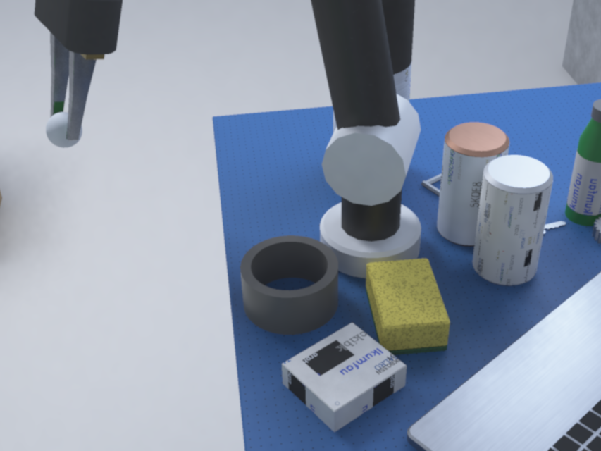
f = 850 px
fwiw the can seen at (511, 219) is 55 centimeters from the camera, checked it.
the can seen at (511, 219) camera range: 55 centimeters
